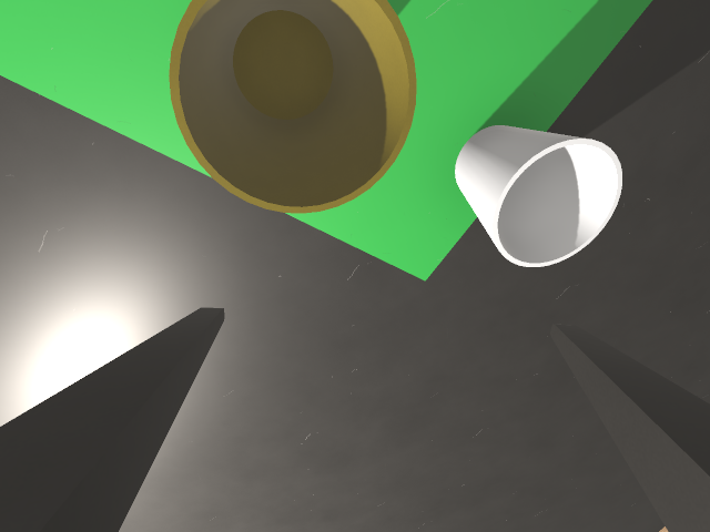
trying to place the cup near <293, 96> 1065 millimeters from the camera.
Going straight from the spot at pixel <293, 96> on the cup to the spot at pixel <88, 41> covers 106 millimeters.
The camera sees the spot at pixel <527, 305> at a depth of 380 millimeters.
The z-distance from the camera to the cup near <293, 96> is 237 millimeters.
